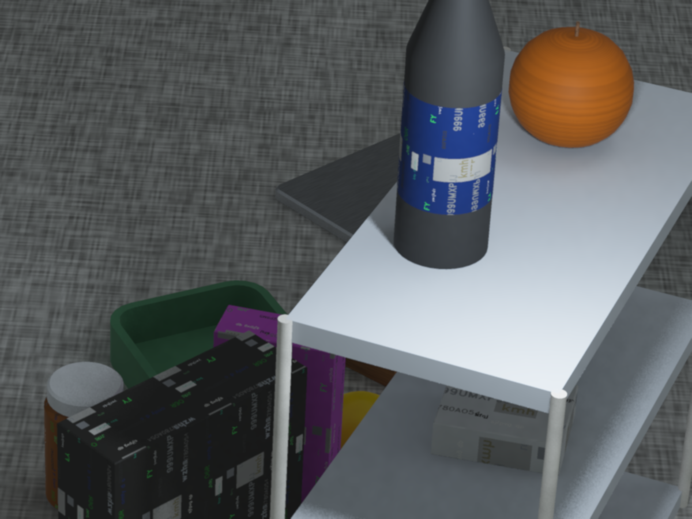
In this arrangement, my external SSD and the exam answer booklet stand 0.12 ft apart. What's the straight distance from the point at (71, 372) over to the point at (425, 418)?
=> Close to 1 ft.
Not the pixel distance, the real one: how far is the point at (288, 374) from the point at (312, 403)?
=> I get 0.9 ft.
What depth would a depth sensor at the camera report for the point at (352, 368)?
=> Close to 7.1 ft.
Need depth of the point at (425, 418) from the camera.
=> Roughly 5.9 ft from the viewpoint.
